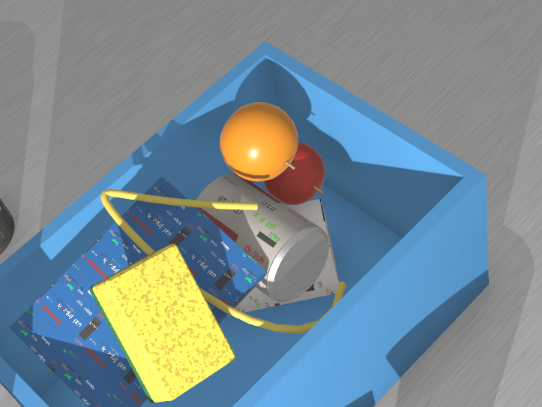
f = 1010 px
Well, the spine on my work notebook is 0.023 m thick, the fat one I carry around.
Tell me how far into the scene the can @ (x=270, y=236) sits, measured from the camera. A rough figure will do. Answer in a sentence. The z-distance from the camera to the can @ (x=270, y=236) is 0.85 m.
